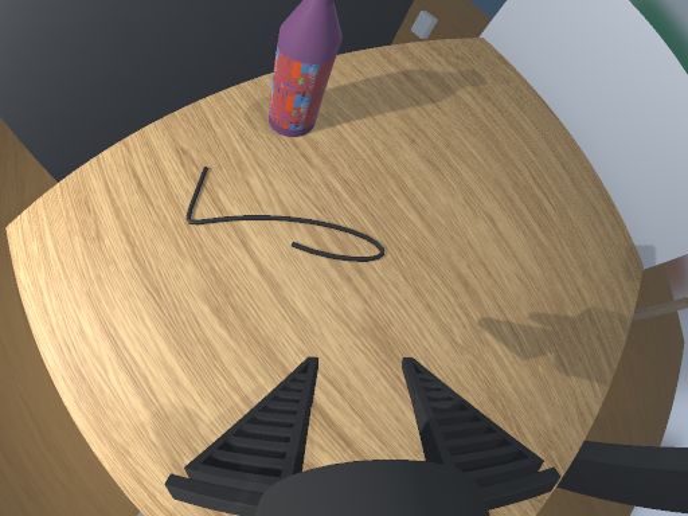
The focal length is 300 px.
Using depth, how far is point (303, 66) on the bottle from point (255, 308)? The straight-line distance between point (303, 66) on the bottle and point (255, 308) is 255mm.
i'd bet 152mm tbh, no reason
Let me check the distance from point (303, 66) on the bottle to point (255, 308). Measured point to point, point (303, 66) on the bottle and point (255, 308) are 255mm apart.
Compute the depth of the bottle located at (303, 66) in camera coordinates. The bottle located at (303, 66) has a depth from the camera of 261mm.
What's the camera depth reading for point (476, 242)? The camera is separated from point (476, 242) by 406mm.
